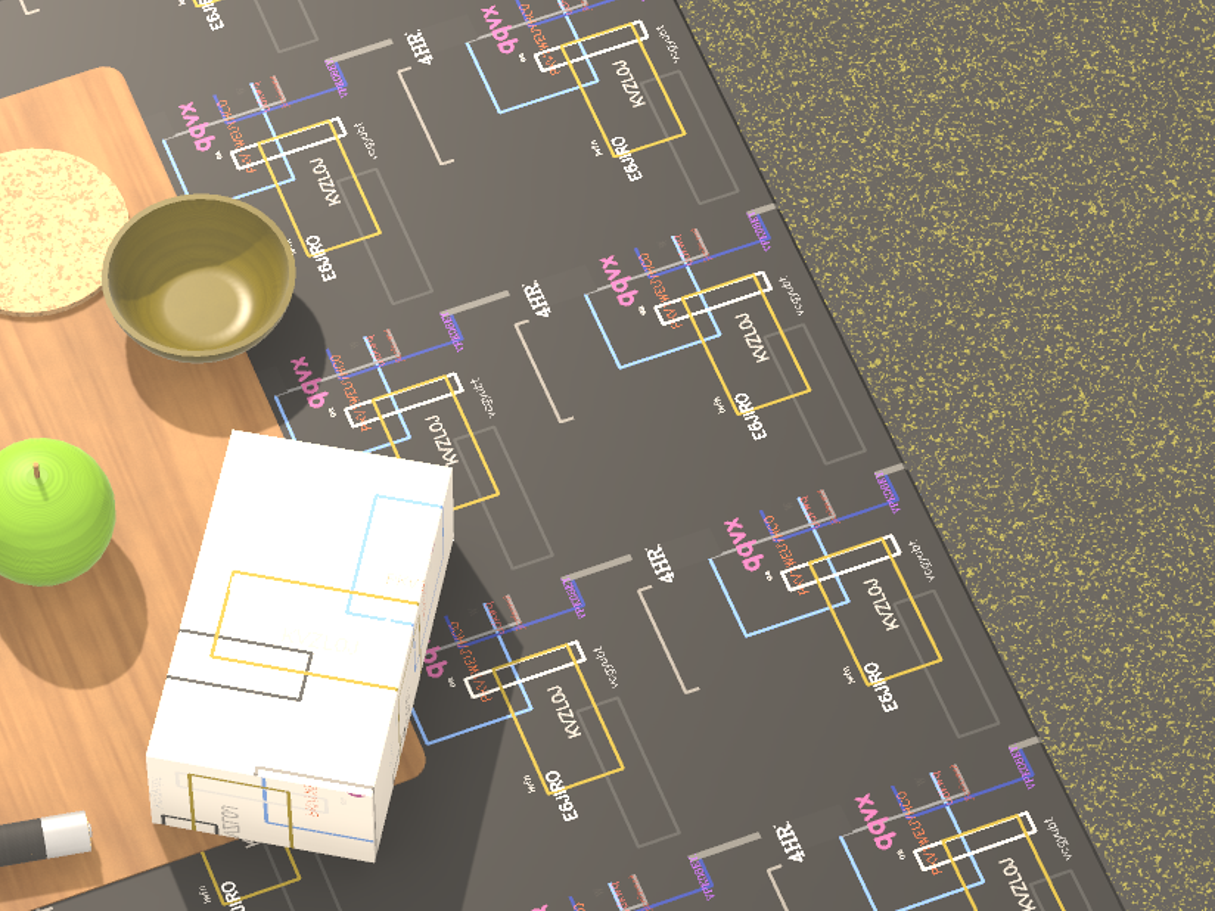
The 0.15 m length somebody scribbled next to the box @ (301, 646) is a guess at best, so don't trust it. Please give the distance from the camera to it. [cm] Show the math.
Actual size ≈ 18.2 cm
Edge pixels: (253, 839), (347, 449)
Size in pixels = √((347 − 253)² + (839 − 449)²) = 401 px
Focal length ≈ 7080 px
Depth = focal length × actual size ÷ size in pixels = 7080 × 18.2 ÷ 401 = 321.3 cm
